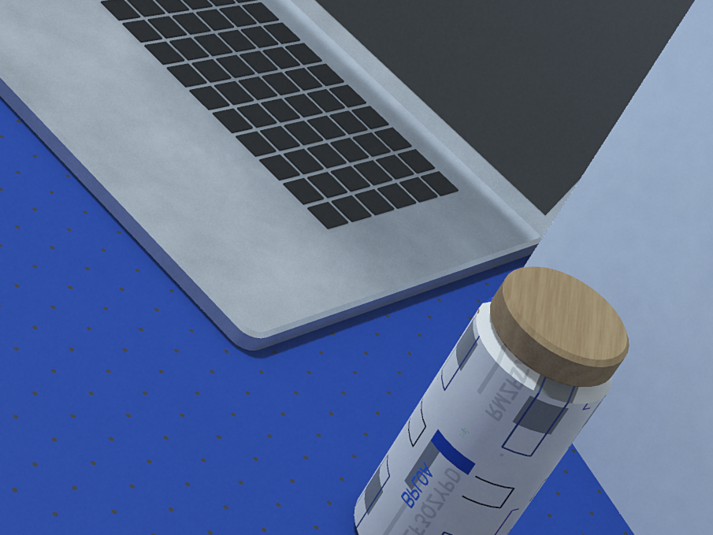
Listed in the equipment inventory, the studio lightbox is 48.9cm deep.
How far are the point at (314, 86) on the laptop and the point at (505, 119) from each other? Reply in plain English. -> They're about 10.7cm apart.
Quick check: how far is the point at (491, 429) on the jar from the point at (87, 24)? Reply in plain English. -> Close to 37.6cm.
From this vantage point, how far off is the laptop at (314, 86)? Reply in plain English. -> It's 108cm away.
